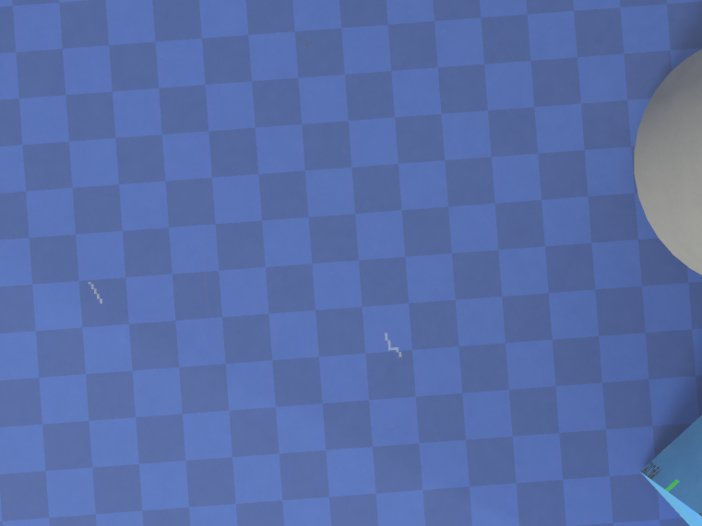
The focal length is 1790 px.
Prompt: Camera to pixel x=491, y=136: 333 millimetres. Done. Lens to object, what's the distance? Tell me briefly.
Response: Depth: 333 millimetres.

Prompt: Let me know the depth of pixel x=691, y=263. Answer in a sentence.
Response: The camera is 325 millimetres from pixel x=691, y=263.

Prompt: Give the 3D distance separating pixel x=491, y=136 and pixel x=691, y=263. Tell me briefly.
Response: Straight line: 44 millimetres.

